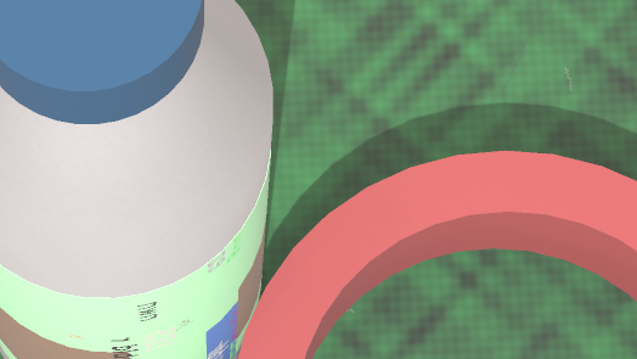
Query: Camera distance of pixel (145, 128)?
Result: About 343 mm
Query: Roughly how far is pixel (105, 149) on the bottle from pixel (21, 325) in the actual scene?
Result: About 77 mm
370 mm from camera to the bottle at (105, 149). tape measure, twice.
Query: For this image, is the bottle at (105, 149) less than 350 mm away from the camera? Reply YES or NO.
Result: NO
